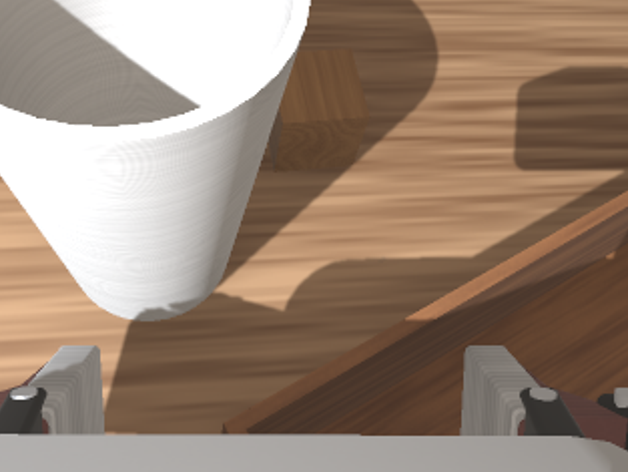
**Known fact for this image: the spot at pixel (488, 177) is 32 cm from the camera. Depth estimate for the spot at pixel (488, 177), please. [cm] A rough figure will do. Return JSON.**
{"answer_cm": 32}

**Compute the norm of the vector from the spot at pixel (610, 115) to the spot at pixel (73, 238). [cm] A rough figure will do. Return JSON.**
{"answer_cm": 27}

